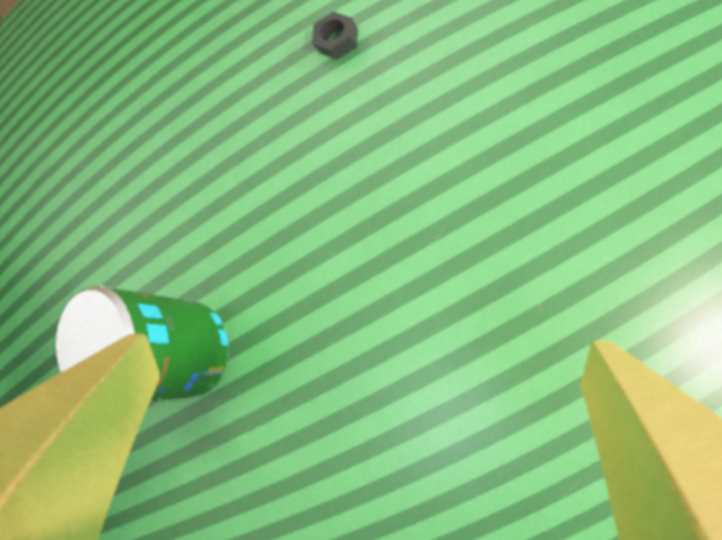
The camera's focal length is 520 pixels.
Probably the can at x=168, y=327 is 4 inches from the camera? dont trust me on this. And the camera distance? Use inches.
12 inches
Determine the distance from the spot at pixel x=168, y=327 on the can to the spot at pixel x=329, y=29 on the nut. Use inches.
10 inches
